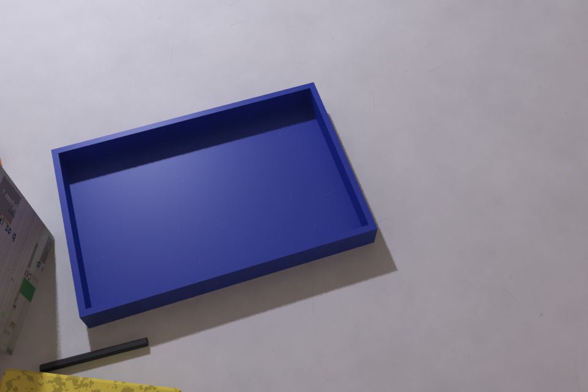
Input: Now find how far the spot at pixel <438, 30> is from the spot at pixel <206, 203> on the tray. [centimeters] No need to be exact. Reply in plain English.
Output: The direct distance between the spot at pixel <206, 203> on the tray and the spot at pixel <438, 30> works out to 26cm.
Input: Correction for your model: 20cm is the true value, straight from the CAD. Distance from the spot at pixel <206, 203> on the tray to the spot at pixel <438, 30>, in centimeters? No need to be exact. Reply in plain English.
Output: Straight-line distance, the spot at pixel <206, 203> on the tray to the spot at pixel <438, 30>: 20cm.
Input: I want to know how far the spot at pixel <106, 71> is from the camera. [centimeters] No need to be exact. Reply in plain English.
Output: The spot at pixel <106, 71> sits 42cm from the camera.
